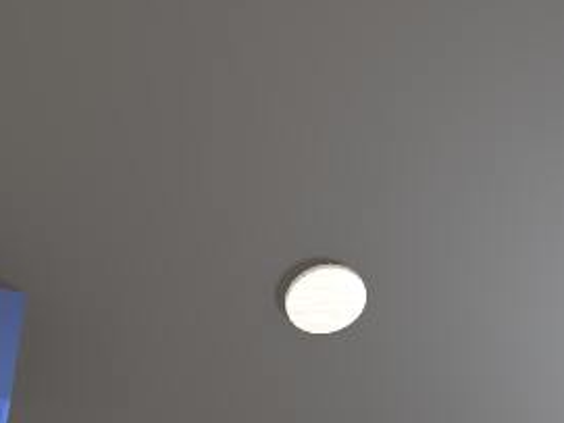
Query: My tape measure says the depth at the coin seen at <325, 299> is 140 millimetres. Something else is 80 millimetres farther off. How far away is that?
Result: 220 millimetres
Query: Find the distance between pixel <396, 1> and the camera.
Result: approximately 119 millimetres
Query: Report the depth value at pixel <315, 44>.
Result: approximately 120 millimetres
